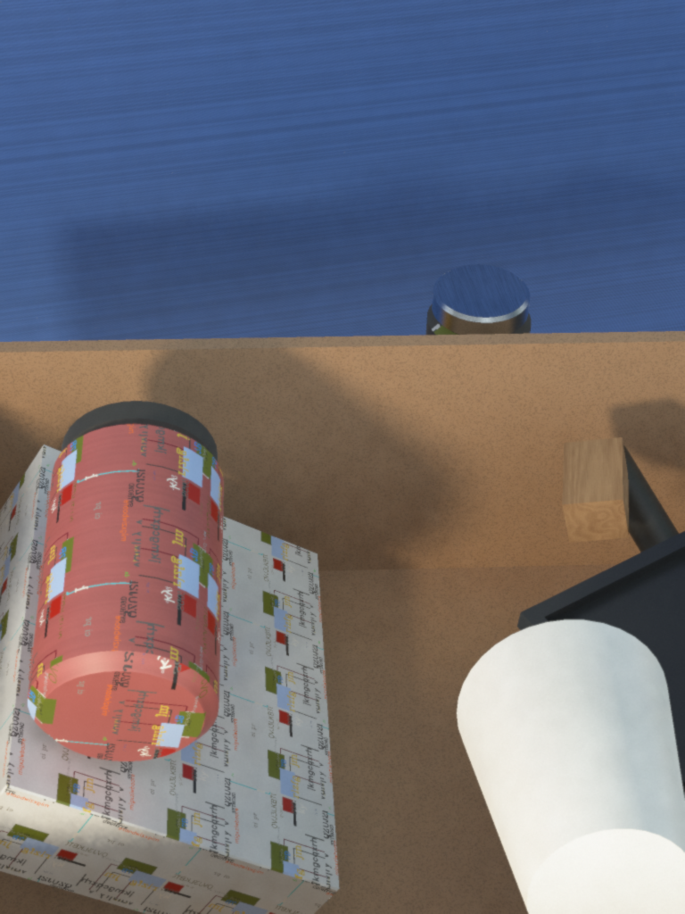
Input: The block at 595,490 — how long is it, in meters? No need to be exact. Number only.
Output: 0.05
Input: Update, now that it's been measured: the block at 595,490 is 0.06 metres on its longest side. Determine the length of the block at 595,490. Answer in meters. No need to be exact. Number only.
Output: 0.06
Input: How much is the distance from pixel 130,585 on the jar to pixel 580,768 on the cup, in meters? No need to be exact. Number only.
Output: 0.23
